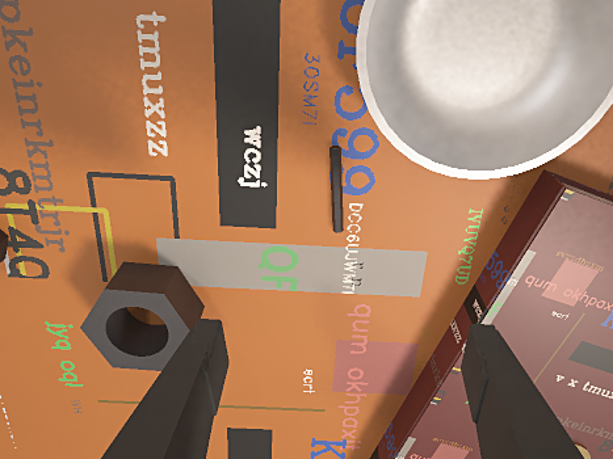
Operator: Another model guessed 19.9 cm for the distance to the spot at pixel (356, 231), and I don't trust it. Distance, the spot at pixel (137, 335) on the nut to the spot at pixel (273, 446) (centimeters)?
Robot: 9.5
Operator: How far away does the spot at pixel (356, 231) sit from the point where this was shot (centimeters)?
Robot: 20.1
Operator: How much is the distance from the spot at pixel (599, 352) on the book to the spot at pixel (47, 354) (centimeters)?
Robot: 23.9
